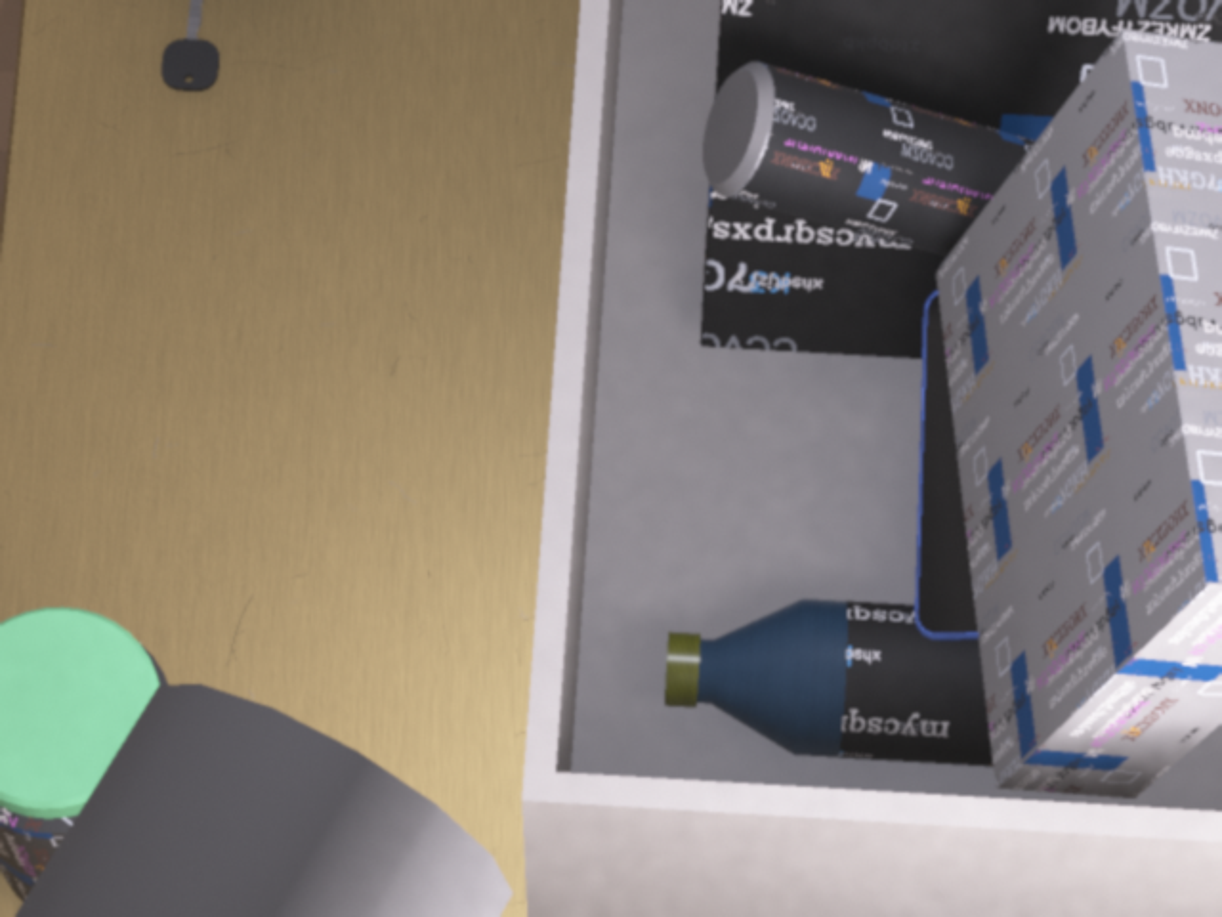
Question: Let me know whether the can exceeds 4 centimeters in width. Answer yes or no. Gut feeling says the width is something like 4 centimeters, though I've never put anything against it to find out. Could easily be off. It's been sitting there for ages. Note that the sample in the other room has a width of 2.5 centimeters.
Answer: yes

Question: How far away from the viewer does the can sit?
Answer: 134 centimeters

